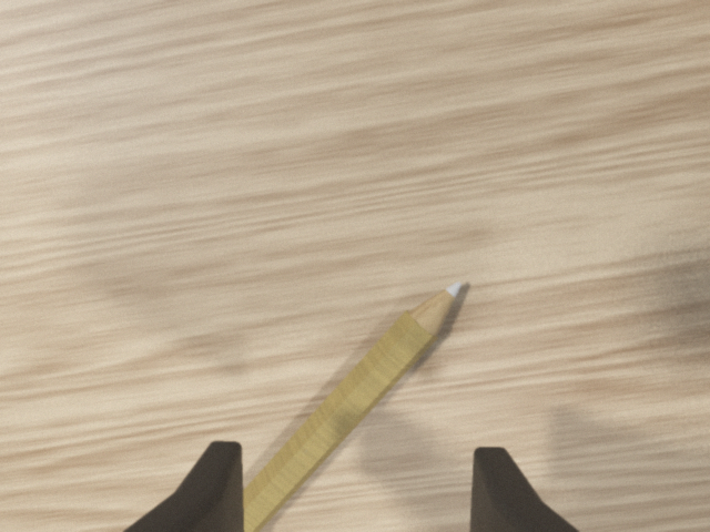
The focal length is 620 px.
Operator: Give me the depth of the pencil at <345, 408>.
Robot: 155 mm
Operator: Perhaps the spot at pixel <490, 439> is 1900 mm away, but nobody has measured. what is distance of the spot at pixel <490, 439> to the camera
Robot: 167 mm
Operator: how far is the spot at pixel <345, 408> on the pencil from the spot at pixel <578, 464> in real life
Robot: 66 mm
